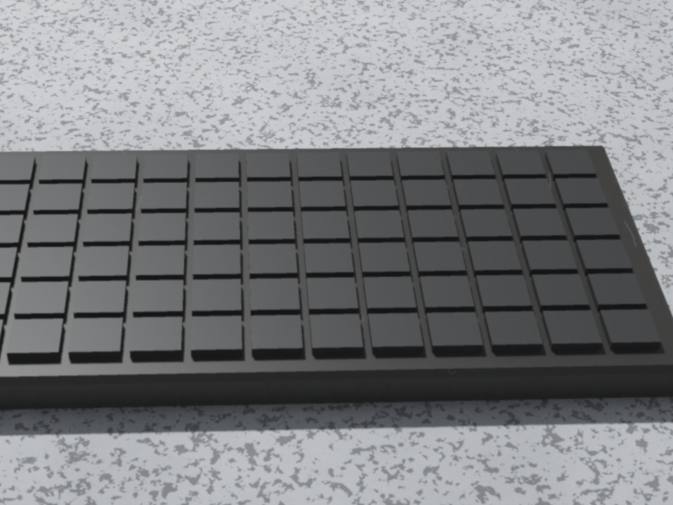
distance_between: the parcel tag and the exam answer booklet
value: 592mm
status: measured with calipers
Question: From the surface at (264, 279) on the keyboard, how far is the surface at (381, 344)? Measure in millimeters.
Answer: Approximately 49 millimetres.

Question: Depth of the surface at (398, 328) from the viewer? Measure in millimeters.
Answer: Approximately 437 millimetres.

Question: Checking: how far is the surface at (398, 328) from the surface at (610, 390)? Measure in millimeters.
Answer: Approximately 70 millimetres.

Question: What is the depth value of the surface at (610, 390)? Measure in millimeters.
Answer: Approximately 435 millimetres.

